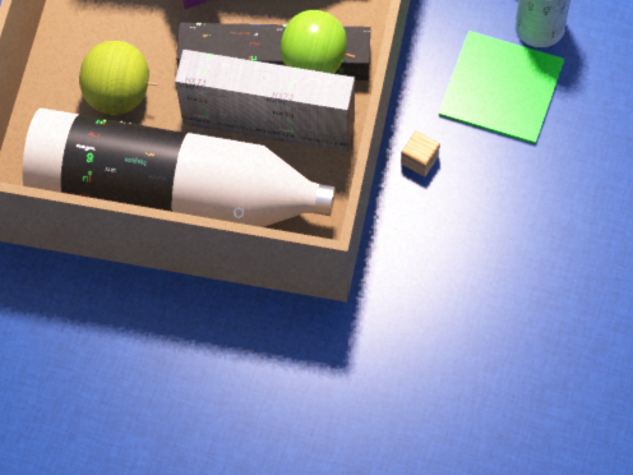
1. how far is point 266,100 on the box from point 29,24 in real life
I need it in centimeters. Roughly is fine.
29
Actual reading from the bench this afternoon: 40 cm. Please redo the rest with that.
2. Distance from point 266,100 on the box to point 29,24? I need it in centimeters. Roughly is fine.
40
